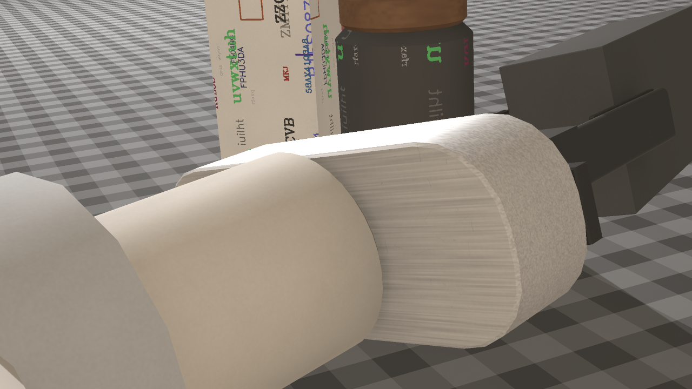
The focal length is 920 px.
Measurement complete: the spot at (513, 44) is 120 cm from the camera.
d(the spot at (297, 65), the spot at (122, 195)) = 22.8 cm.
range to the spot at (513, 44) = 120 cm.
